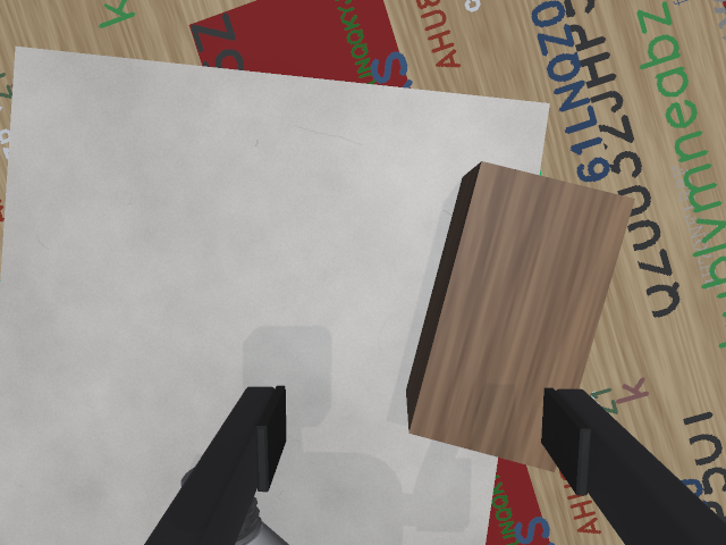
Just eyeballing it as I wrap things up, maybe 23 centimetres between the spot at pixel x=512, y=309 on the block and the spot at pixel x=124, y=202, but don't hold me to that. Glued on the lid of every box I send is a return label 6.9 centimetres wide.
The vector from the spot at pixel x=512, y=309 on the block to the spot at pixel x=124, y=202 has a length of 16.4 centimetres.
